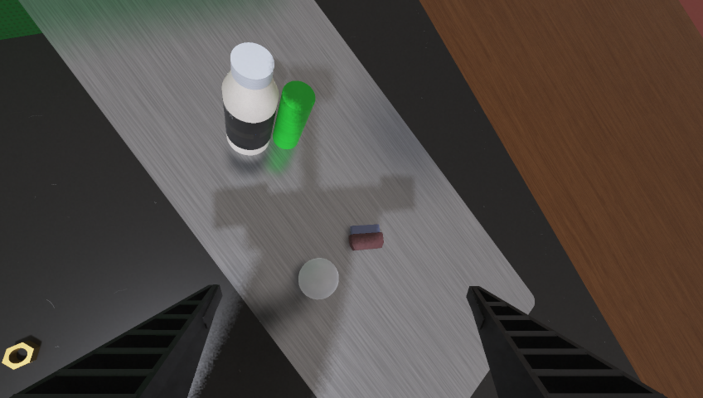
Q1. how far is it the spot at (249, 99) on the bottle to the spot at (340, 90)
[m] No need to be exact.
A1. 0.18 m

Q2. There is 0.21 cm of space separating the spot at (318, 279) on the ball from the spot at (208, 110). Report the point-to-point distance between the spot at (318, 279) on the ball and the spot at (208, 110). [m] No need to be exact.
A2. I think there's been a mix-up: it looks like 0.21 m, not 0.21 cm.

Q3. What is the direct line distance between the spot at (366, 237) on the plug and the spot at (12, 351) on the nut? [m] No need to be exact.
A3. 0.3 m

